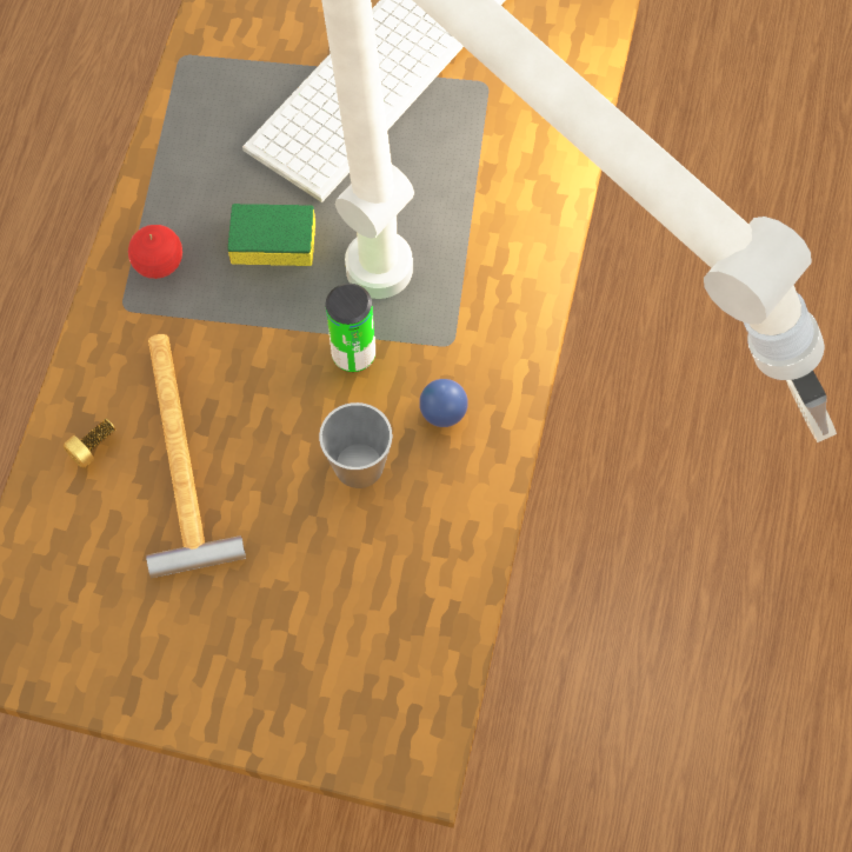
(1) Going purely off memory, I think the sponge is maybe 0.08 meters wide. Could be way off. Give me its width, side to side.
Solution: Probably around 0.1 meters.
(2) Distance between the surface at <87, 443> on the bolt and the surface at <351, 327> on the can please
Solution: About 0.34 meters apart.
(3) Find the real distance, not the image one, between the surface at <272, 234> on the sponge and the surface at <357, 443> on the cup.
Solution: It's about 0.29 meters.
